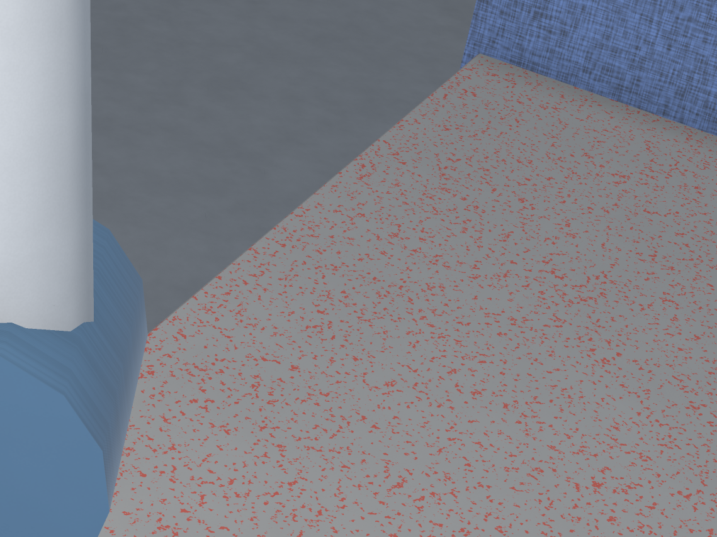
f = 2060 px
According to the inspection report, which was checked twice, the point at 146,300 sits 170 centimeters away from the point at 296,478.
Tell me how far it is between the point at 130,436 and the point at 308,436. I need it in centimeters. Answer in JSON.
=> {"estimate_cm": 10}
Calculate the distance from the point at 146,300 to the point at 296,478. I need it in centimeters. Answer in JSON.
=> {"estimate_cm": 170}
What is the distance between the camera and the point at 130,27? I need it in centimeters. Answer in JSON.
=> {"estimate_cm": 363}
